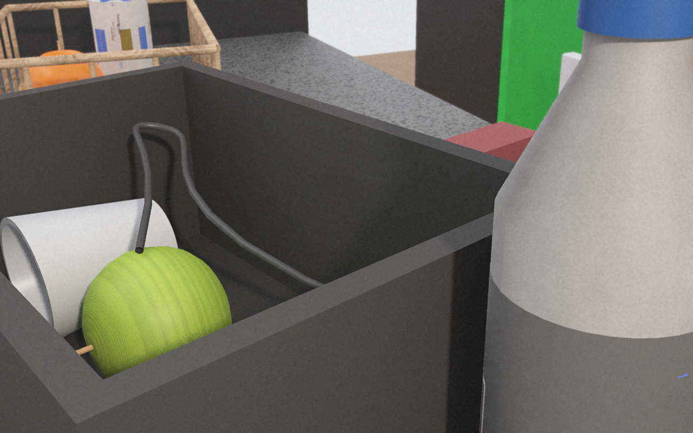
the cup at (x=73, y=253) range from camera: 380 mm
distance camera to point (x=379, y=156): 356 mm
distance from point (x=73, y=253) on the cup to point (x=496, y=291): 245 mm
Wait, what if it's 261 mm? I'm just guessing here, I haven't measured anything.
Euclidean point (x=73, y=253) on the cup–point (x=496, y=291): 245 mm
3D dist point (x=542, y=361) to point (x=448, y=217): 137 mm
